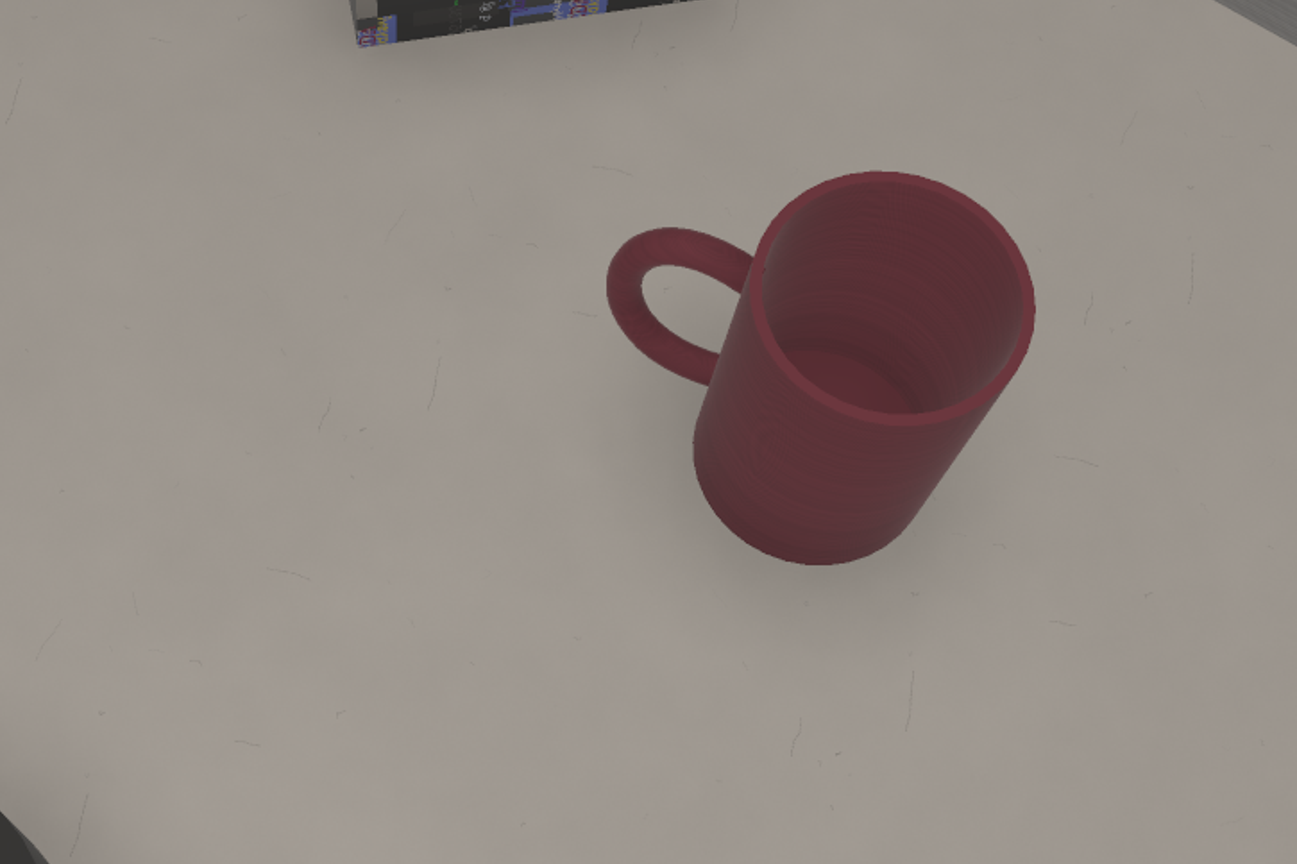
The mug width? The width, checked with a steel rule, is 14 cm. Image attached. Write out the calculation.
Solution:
Physical size ≈ 14.0 cm (as stated)
There's nothing to calculate: the width is 14.0 cm.
